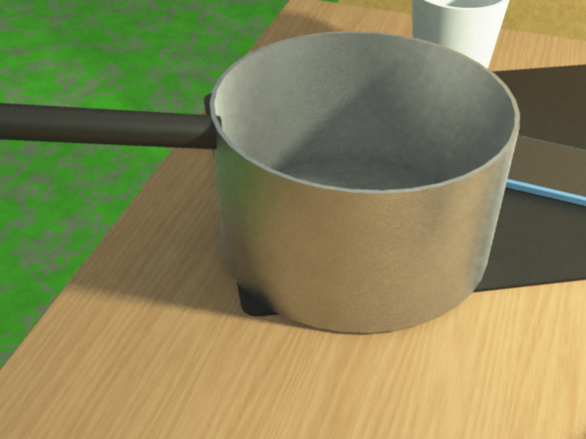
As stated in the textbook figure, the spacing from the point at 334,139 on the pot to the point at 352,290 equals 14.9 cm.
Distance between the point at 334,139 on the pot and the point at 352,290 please 14.9 cm.
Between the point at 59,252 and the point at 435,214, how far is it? 97.6 cm.
